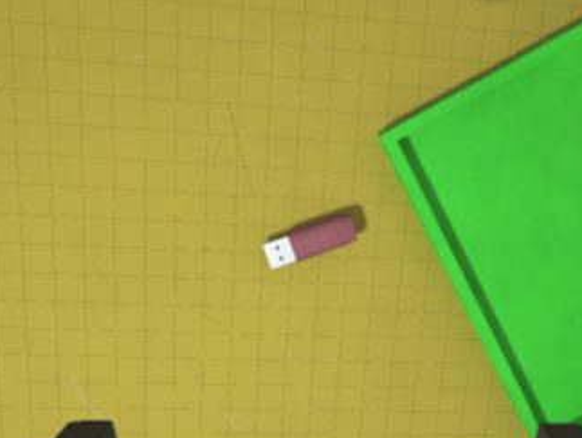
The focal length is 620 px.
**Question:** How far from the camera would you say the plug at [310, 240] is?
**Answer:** roughly 28 cm

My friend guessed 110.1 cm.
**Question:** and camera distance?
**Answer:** roughly 28 cm

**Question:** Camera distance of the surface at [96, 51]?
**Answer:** roughly 27.2 cm

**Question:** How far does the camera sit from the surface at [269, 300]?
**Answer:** roughly 29.5 cm

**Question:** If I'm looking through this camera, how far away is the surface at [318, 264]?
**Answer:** roughly 29.3 cm

